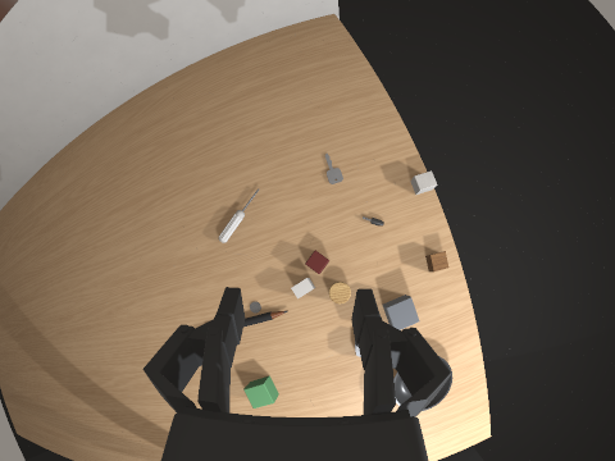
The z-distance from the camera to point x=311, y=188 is 44.1 cm.
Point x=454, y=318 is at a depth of 38.1 cm.
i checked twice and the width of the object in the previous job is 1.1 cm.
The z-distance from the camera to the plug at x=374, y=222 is 41.1 cm.
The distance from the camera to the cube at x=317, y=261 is 39.6 cm.
